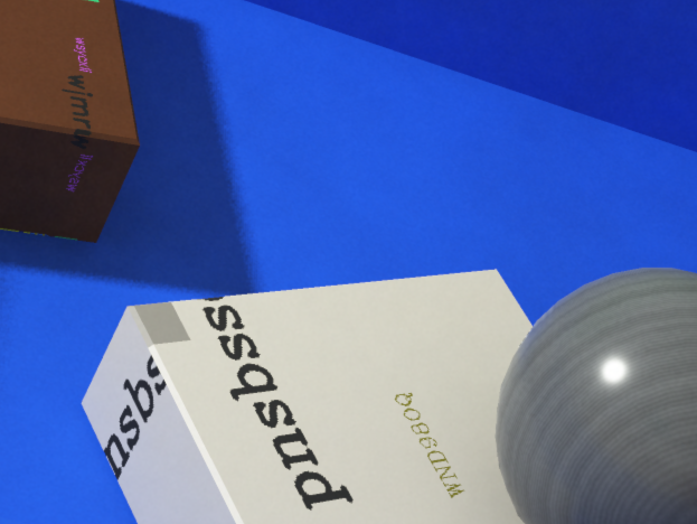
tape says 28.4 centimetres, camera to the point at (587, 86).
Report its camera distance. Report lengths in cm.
28.4 centimetres

